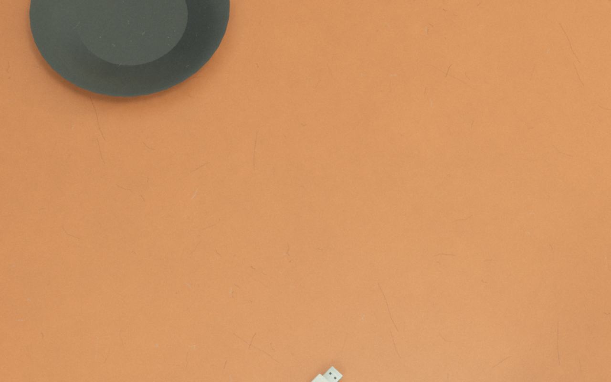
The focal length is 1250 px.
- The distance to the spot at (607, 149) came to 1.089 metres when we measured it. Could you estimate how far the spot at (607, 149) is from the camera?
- The depth of the spot at (607, 149) is 1.089 metres.
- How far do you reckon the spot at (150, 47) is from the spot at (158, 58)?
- The vector from the spot at (150, 47) to the spot at (158, 58) has a length of 0.013 metres.
